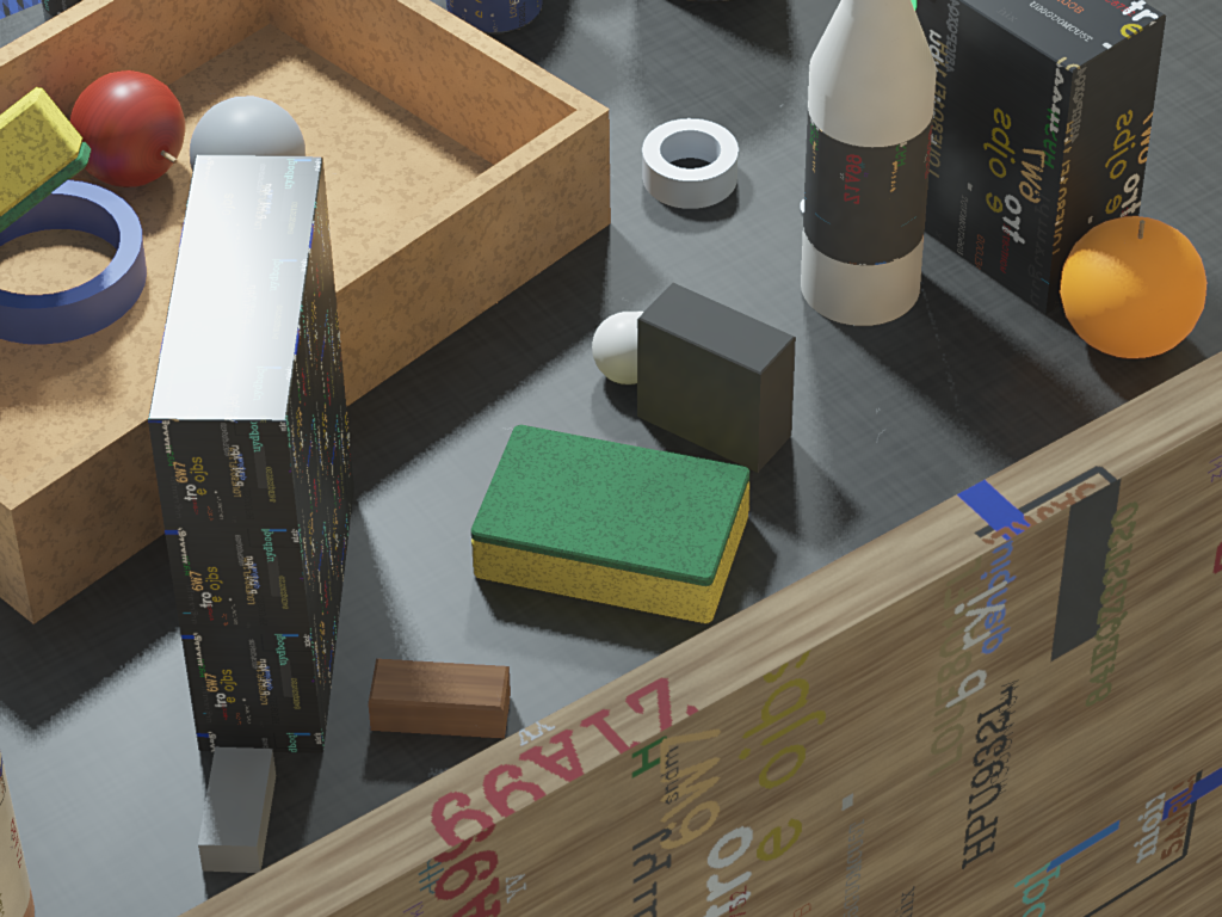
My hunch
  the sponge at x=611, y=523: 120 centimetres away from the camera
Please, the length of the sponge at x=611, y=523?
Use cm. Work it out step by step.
Depth ≈ 151.5 cm
Edge pixels: (484, 497), (736, 547)
Size in pixels = √((736 − 484)² + (547 − 497)²) = 257 px
Focal length ≈ 3310 px
True size = depth × size in pixels / focal length = 151.5 × 257 / 3310 = 11.8 cm
